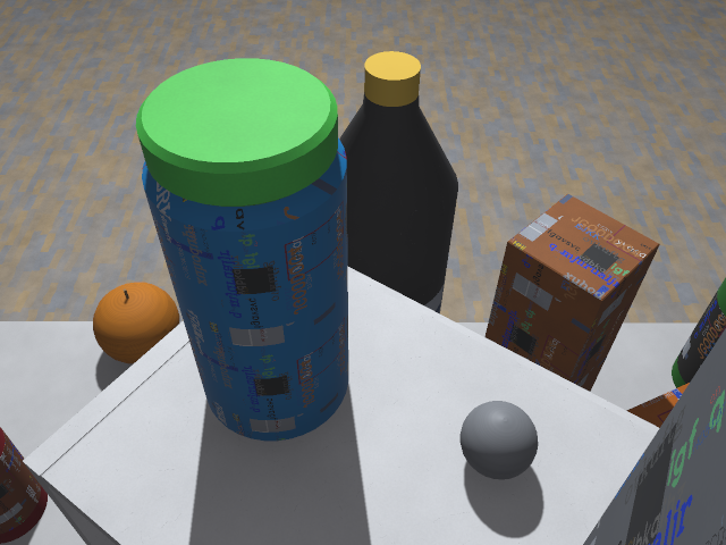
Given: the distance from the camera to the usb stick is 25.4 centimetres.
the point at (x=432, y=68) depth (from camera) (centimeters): 215.5
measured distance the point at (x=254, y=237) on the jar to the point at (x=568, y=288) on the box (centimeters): 28.4
